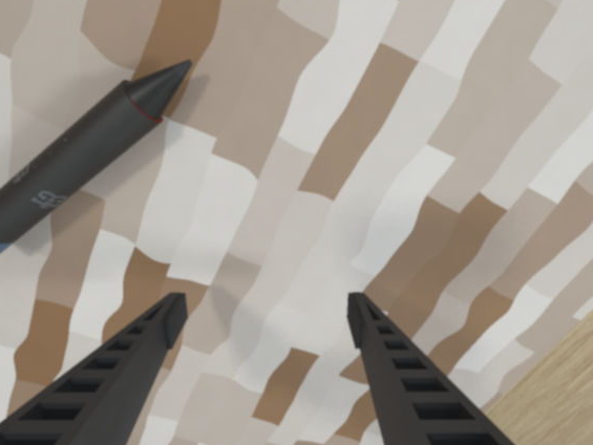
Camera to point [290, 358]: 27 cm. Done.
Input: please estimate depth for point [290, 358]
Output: 27 cm
